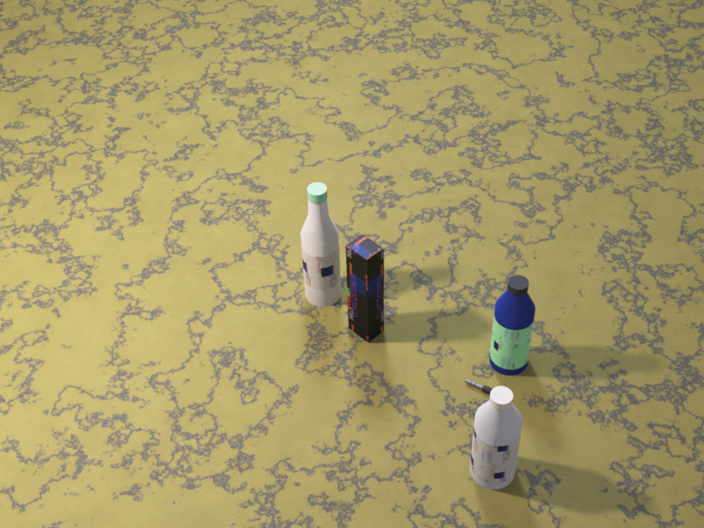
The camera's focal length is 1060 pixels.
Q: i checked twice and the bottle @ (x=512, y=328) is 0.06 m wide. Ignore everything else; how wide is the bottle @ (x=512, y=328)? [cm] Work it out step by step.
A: True size = 6.0 cm (given)
Answer: 6.0 cm
